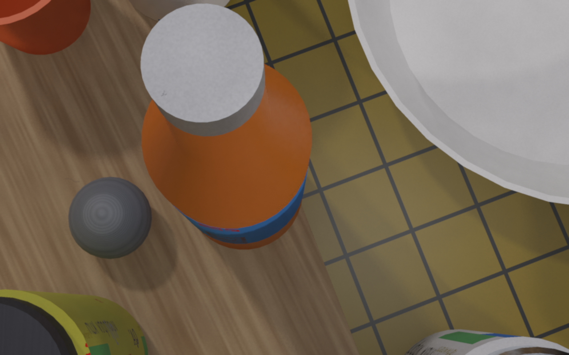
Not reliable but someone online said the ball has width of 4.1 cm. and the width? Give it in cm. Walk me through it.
Distance ≈ 40.6 cm
Edges: (80, 189), (139, 247)
Apparent size = √((139 - 80)² + (247 - 189)²) = 83 px
Focal length ≈ 850 px
True size = distance · apparent size / focal length = 40.6 · 83 / 850 = 4.0 cm
